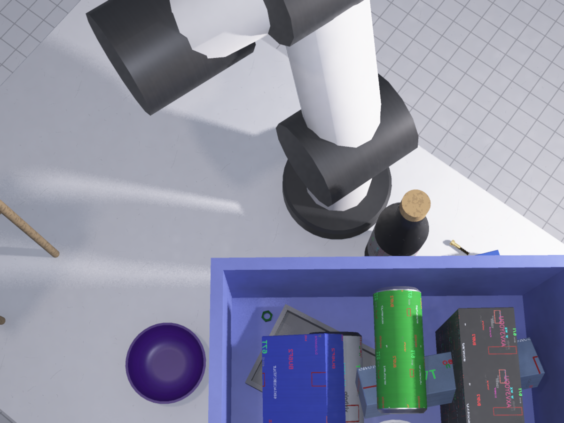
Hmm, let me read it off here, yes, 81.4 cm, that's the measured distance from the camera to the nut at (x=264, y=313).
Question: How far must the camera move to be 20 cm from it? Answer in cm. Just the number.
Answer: 61.4

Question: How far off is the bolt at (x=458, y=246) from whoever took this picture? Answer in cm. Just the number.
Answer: 83.7

